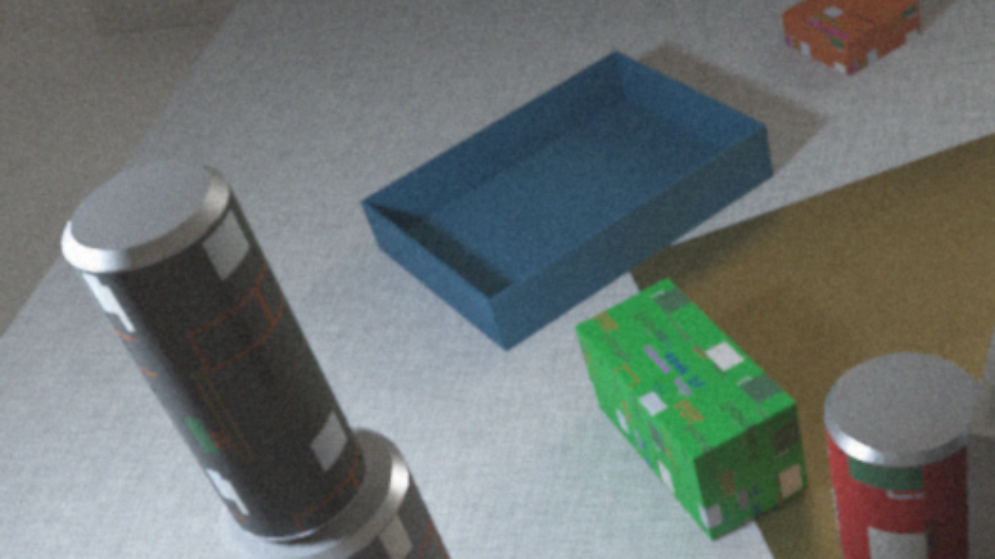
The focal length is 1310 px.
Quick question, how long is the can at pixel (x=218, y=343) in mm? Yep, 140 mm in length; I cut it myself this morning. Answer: 140 mm
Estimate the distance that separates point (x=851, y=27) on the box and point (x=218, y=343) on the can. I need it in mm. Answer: about 737 mm
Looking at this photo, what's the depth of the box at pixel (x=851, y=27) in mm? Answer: about 1016 mm
